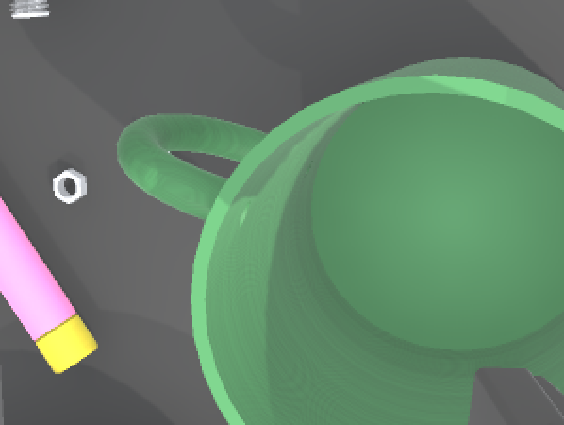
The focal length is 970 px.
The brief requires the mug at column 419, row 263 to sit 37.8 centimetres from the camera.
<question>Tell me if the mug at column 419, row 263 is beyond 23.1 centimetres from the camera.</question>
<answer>Yep</answer>
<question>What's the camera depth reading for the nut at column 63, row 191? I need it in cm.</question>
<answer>31.6</answer>
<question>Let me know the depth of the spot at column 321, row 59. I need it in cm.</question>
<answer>29.3</answer>
